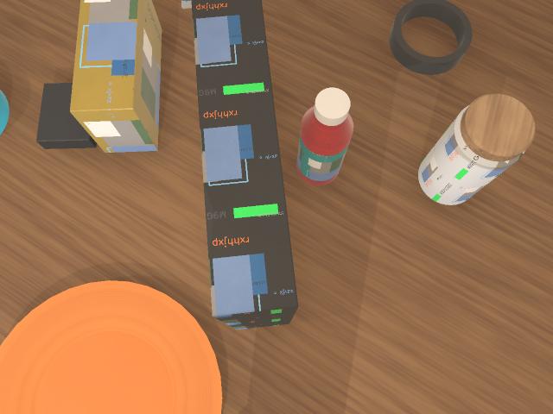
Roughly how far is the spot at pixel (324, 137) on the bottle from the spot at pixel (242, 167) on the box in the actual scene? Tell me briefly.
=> About 5 inches apart.
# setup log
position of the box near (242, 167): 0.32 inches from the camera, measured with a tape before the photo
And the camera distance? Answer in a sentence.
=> I think there's been a mix-up: it looks like 12.6 inches, not 0.32 inches.
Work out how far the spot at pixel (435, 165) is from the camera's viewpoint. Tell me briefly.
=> Around 18.4 inches.
